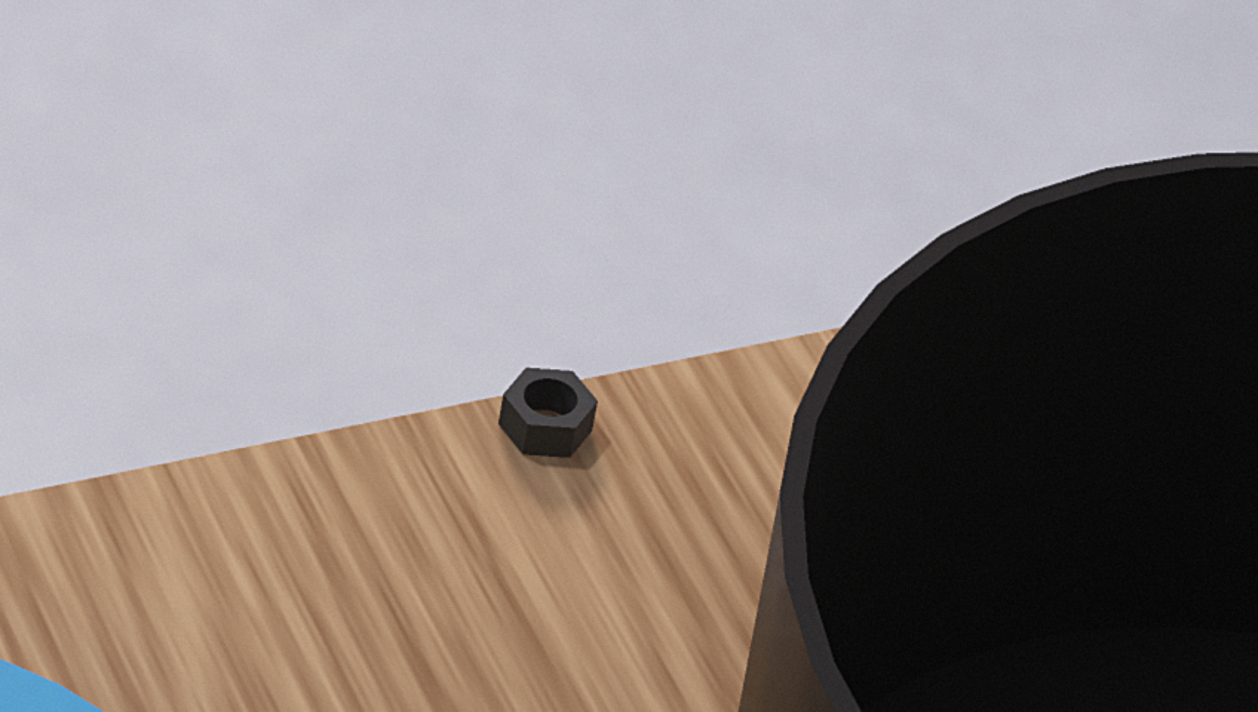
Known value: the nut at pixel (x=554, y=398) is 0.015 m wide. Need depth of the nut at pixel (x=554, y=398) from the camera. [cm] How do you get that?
Actual size ≈ 1.5 cm (given)
Opposite edges: (501, 409), (594, 416)
Apparent size = √((594 − 501)² + (416 − 409)²) = 93 px
Focal length ≈ 4830 px
Distance from the camera = focal length × actual size ÷ apparent size = 4830 × 1.5 ÷ 93 = 77.9 cm
